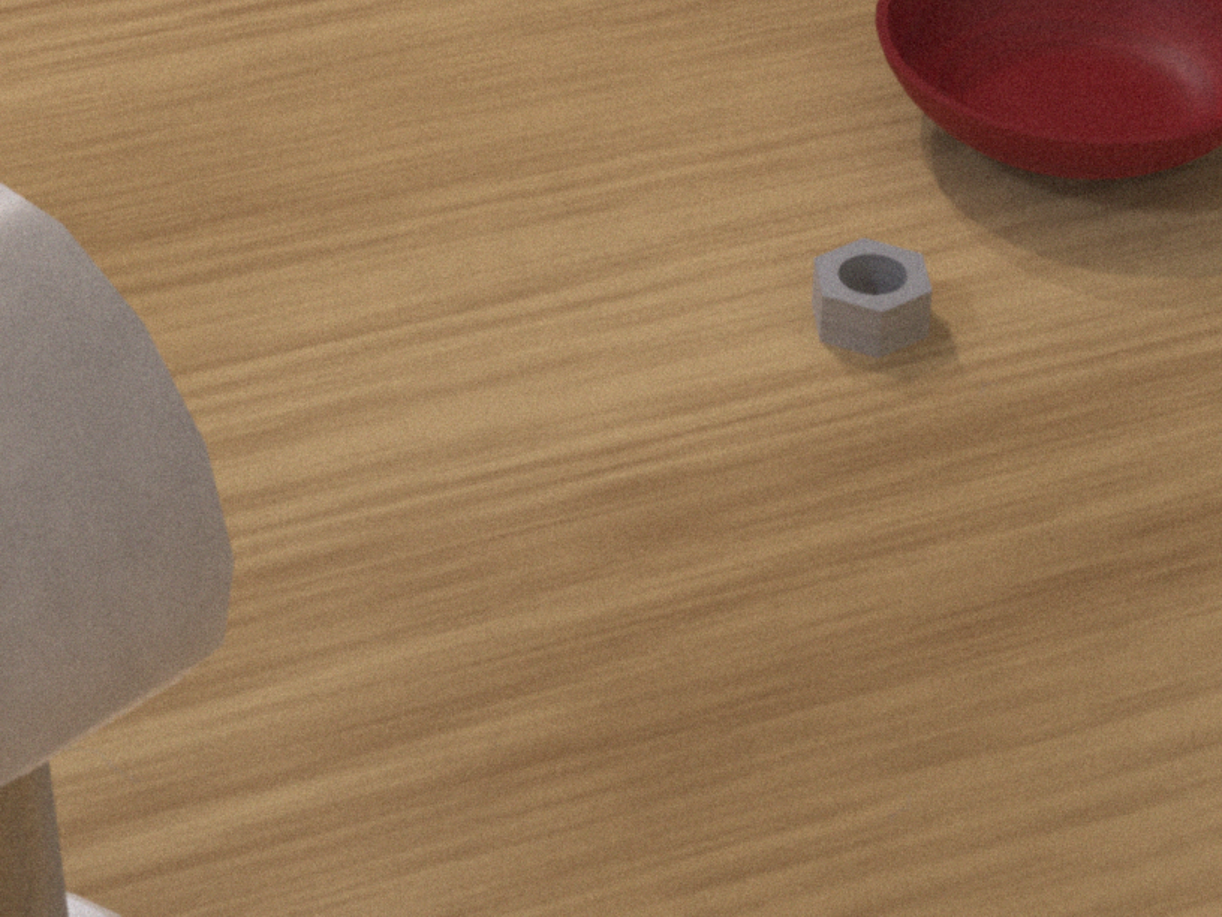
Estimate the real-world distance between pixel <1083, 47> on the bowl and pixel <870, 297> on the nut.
~140 mm
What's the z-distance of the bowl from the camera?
~884 mm
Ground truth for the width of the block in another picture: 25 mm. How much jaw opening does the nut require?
~27 mm
